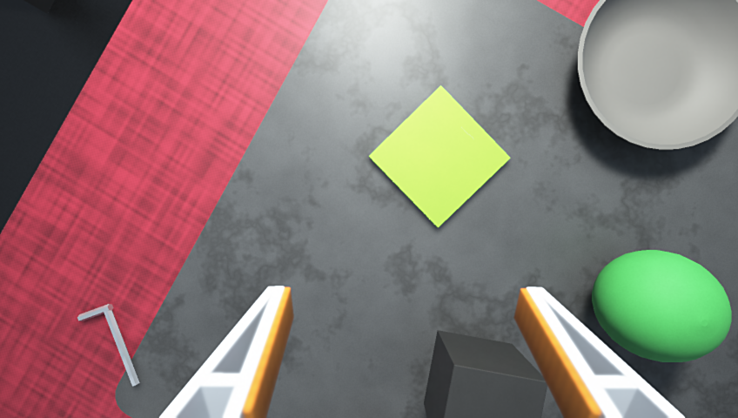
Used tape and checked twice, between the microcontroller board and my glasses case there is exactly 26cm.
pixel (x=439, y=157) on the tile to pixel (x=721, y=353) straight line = 25cm
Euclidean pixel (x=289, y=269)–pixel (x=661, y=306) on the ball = 23cm
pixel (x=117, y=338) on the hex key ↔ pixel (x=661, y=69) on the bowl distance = 43cm
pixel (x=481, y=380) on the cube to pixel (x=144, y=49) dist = 31cm
